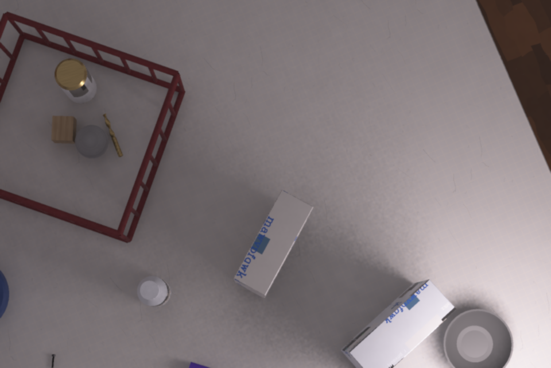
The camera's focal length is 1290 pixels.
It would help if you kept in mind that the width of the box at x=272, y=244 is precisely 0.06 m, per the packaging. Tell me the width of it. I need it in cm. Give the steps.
True span ≈ 6.0 cm (from the question)
Answer: 6.0 cm
